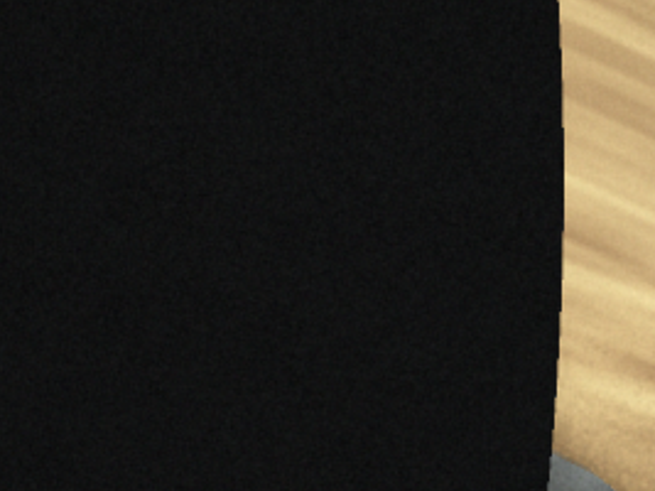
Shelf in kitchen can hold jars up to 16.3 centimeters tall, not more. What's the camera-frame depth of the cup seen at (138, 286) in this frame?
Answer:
0.3 centimeters
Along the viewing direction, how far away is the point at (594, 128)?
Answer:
10 centimeters
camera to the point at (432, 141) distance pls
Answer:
0.3 centimeters
